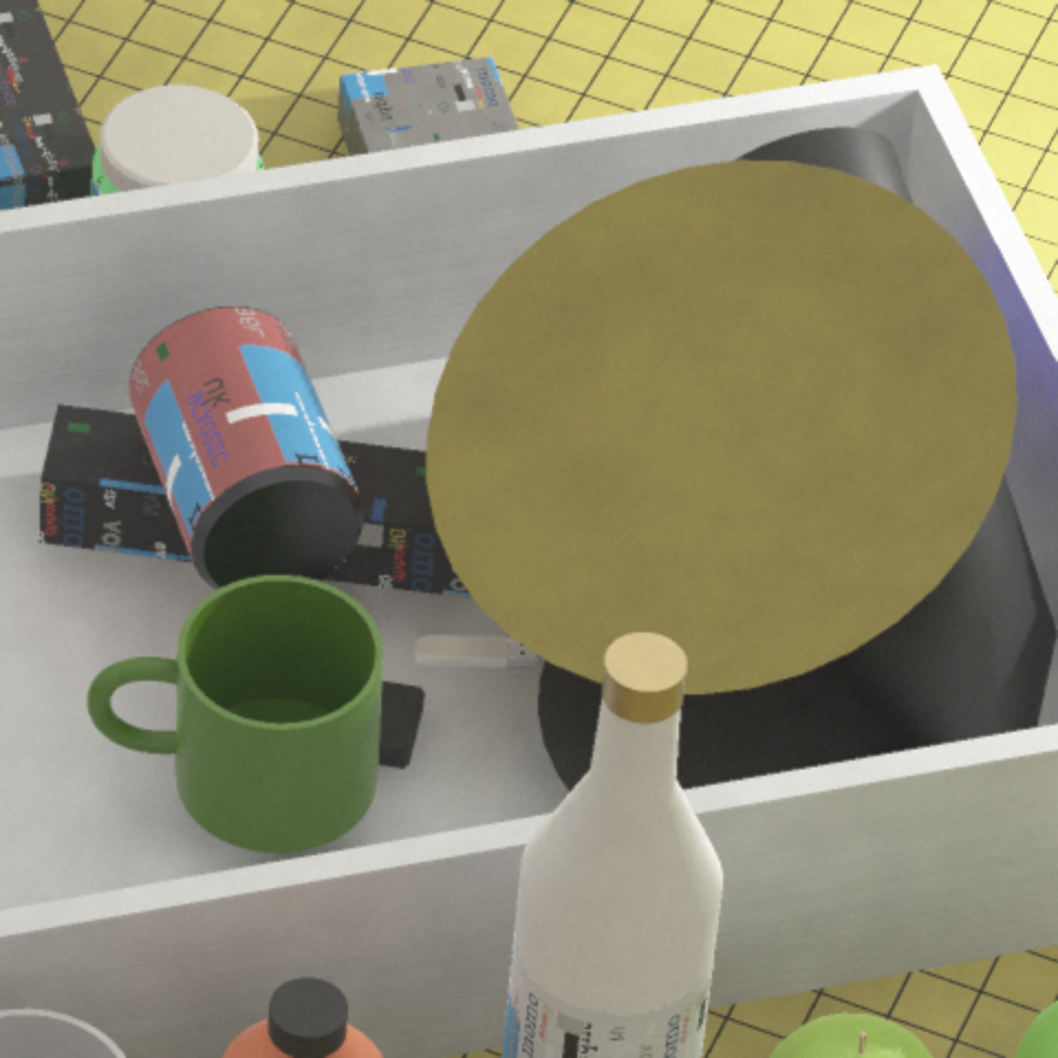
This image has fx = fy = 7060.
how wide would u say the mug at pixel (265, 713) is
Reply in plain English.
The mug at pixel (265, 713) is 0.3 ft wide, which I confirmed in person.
In reality, the mug at pixel (265, 713) is 0.3 ft wide.
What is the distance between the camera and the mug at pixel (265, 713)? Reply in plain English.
The distance from the camera to the mug at pixel (265, 713) is 8.2 ft.
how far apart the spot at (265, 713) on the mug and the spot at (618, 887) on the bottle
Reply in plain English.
Between the spot at (265, 713) on the mug and the spot at (618, 887) on the bottle, the distance is 1 ft.
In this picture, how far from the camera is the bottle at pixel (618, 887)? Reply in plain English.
The distance between the lens and the bottle at pixel (618, 887) is 7.3 ft.
